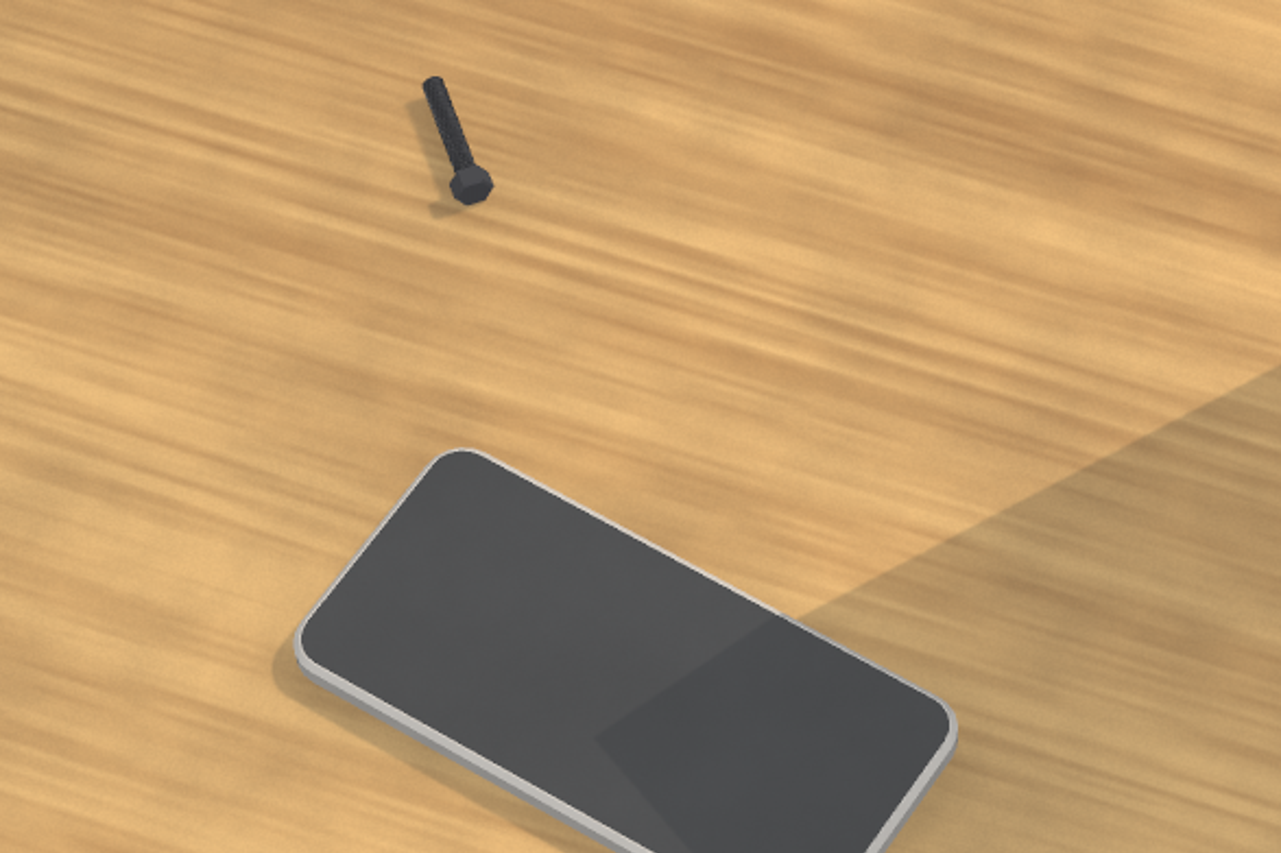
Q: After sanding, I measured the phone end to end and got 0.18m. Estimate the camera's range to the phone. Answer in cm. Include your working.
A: Physical size ≈ 18.0 cm (given)
Edges: (365, 543), (892, 839)
Size in the image = √((892 - 365)² + (839 - 543)²) = 604 px
Focal length ≈ 4940 px
Depth = focal length · physical size / size in the image = 4940 · 18.0 / 604 = 147.2 cm
